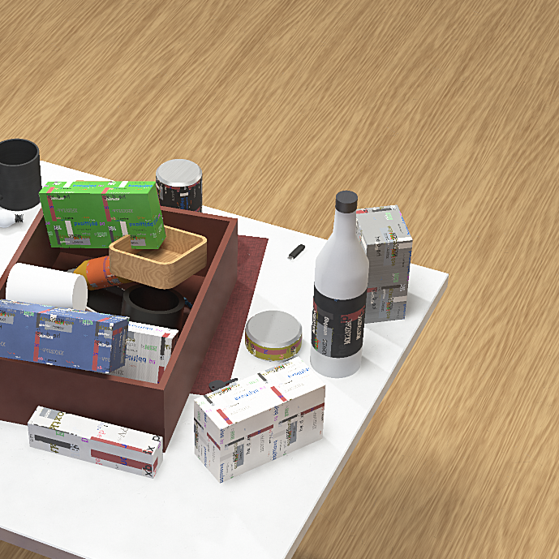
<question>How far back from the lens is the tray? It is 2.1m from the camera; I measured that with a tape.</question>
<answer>2.1m</answer>
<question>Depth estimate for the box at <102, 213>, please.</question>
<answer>2.09m</answer>
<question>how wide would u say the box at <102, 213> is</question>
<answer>0.08m</answer>
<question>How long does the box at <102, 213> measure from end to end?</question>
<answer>0.15m</answer>
